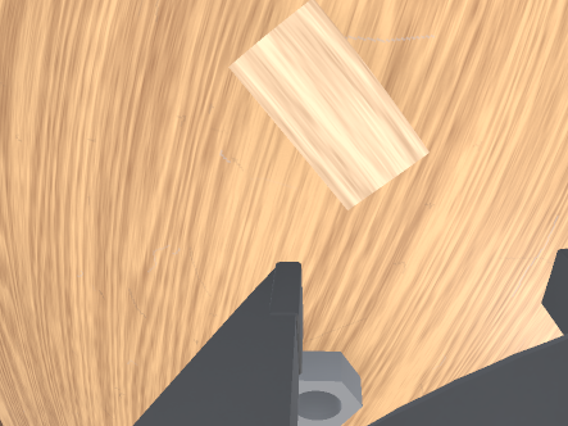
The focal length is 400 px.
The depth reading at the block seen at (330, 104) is 89mm.
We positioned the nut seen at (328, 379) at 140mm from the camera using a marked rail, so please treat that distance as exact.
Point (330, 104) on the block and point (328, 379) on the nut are 101mm apart.
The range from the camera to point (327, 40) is 81mm.
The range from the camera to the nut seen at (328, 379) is 140mm.
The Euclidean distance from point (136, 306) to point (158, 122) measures 78mm.
